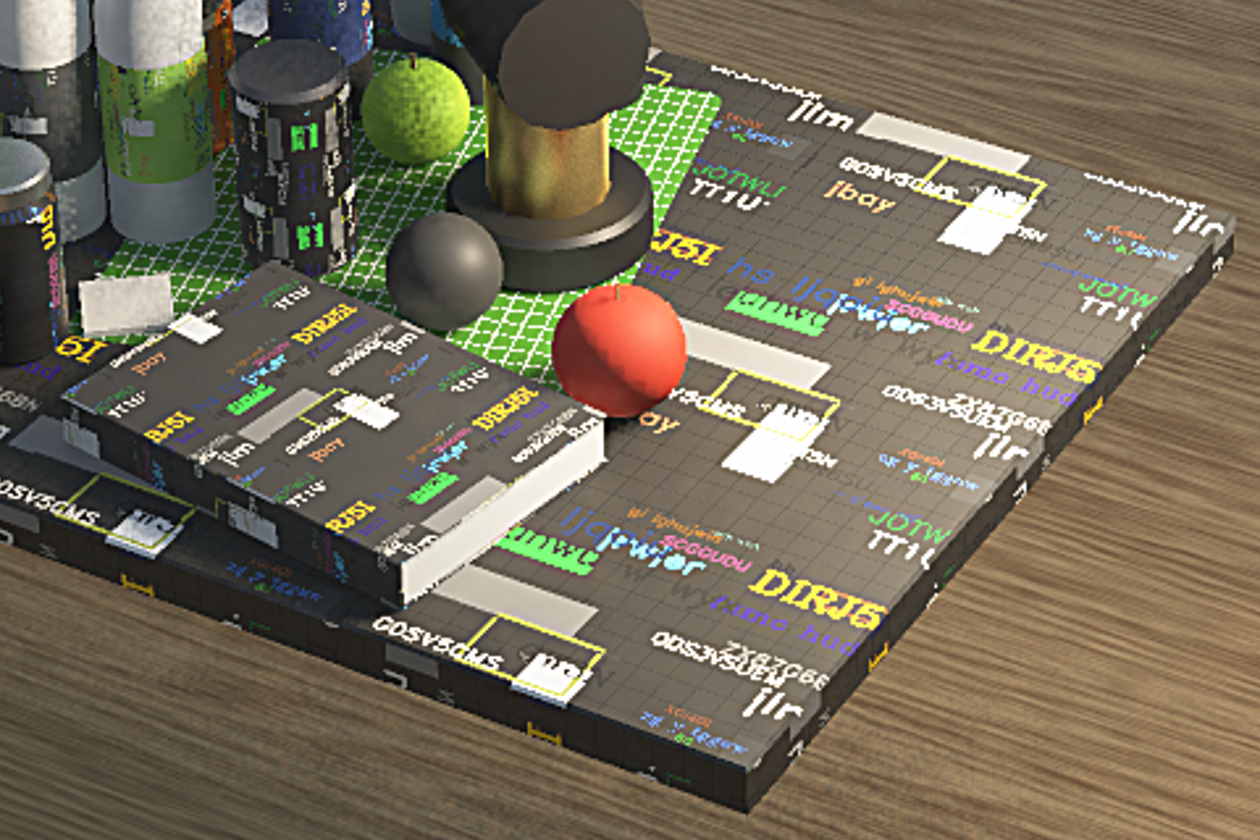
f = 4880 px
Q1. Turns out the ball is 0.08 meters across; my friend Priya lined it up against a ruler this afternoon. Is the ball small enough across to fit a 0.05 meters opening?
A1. no

